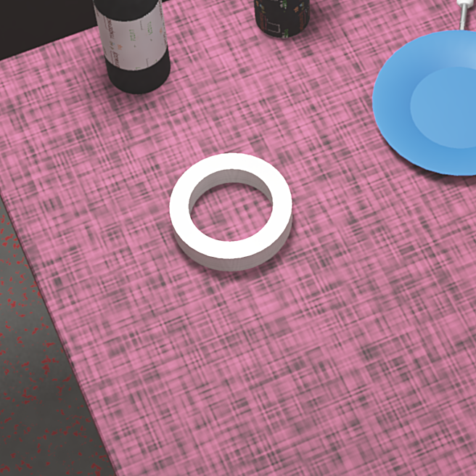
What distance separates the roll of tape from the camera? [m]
approx. 1.69 m
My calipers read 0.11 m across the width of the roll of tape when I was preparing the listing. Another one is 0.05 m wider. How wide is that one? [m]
0.16 m
